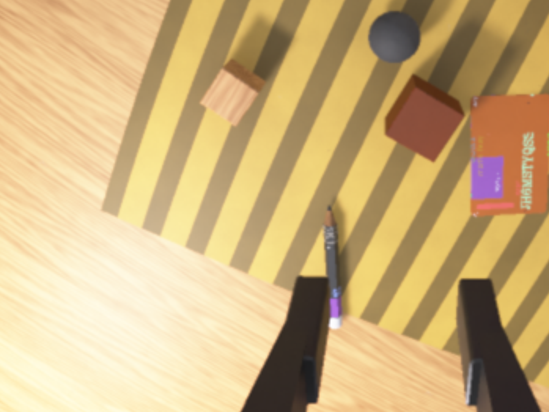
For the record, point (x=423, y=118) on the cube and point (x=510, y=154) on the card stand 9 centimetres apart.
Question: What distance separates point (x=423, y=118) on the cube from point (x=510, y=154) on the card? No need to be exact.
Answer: 9 centimetres

